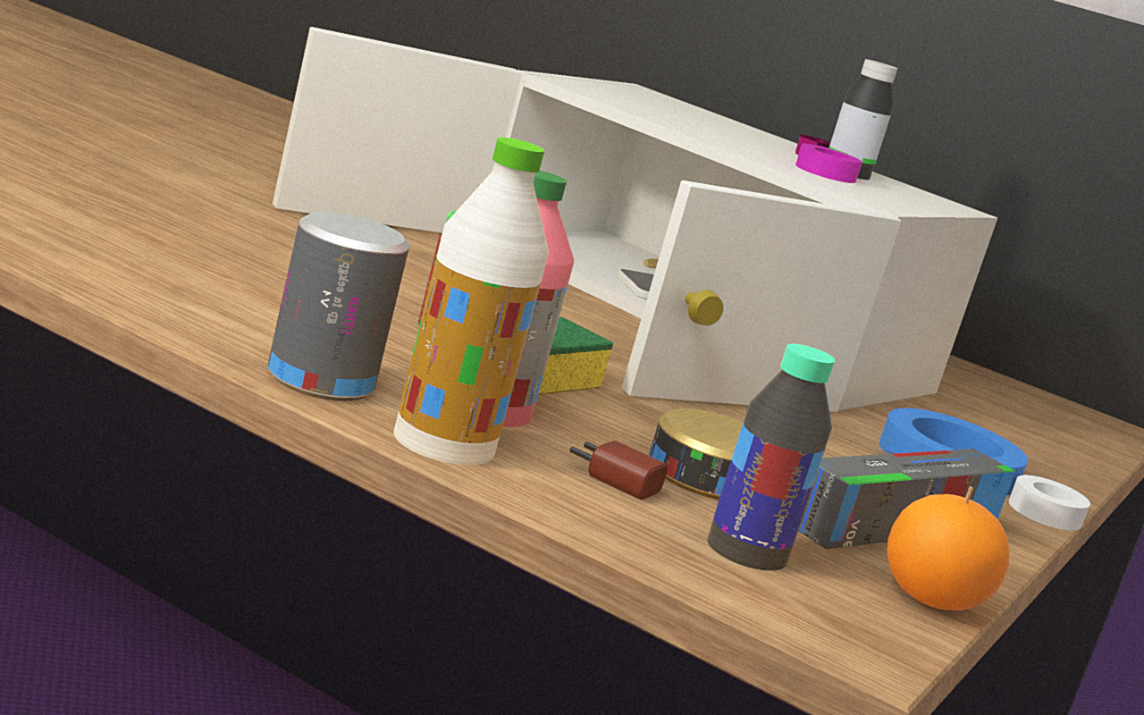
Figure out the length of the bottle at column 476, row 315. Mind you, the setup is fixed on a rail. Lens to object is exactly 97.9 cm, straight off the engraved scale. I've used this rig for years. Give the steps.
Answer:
Depth = 97.9 cm, as given
Edges: (441, 460), (521, 141)
Size in the image = √((521 - 441)² + (460 - 141)²) = 329 px
Focal length ≈ 1590 px
Actual size = depth · size in the image / focal length = 97.9 · 329 / 1590 = 20.3 cm
